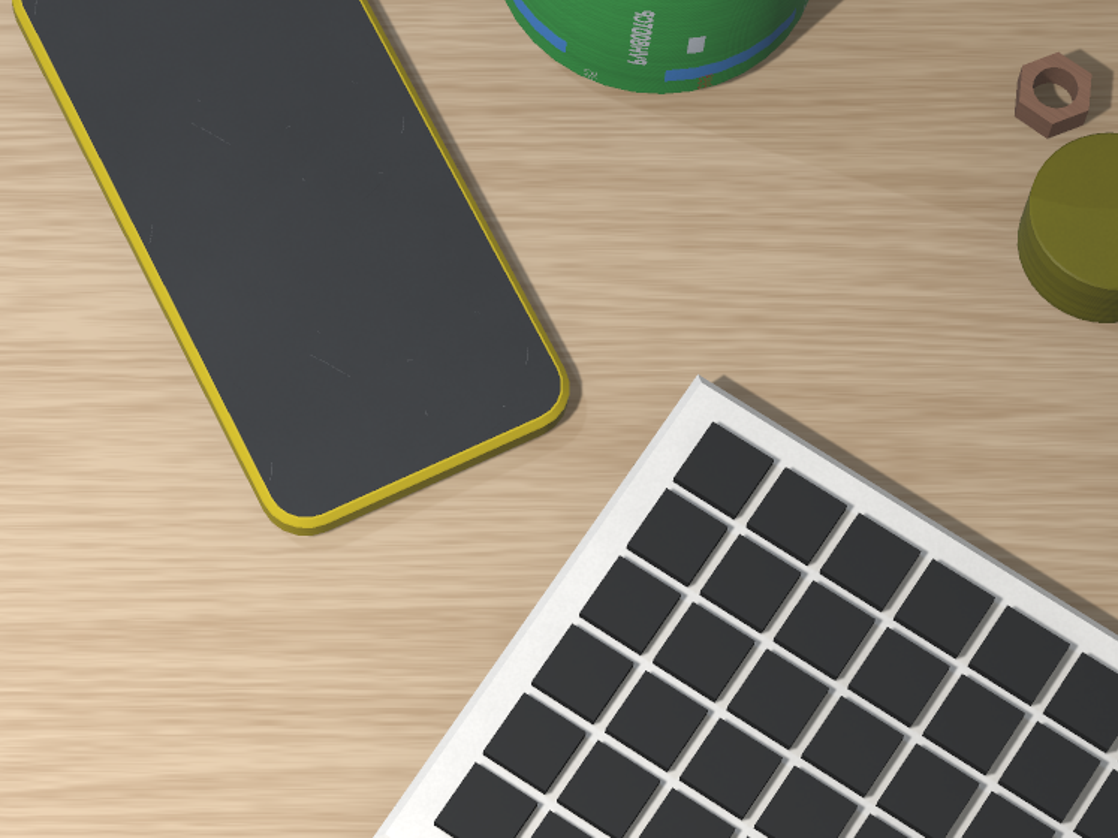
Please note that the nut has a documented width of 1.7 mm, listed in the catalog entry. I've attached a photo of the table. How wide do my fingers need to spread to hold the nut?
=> I think there's been a mix-up: it looks like 1.7 cm, not 1.7 mm.
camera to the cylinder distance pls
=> 107.1 cm.
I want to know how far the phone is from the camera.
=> 108.4 cm.
